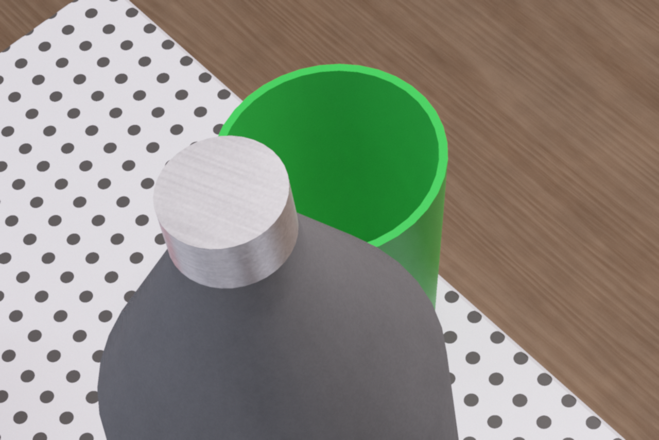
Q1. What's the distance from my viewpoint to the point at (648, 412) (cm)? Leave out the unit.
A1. 176.5

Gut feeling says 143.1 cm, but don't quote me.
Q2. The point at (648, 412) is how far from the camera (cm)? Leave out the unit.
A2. 176.5

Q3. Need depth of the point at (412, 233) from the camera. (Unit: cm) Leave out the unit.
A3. 69.5

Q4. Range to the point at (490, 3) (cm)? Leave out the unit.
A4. 203.7

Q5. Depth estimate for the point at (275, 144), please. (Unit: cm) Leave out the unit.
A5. 74.7

